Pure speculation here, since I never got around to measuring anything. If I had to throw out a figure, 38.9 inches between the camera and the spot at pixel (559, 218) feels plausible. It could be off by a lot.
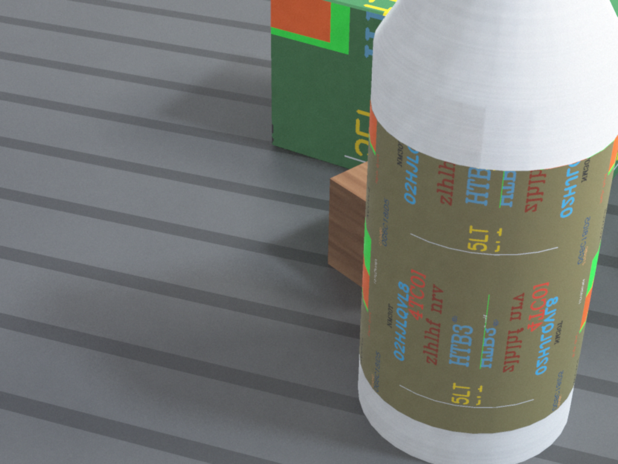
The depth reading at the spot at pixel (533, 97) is 11.4 inches.
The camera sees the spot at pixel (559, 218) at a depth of 12.3 inches.
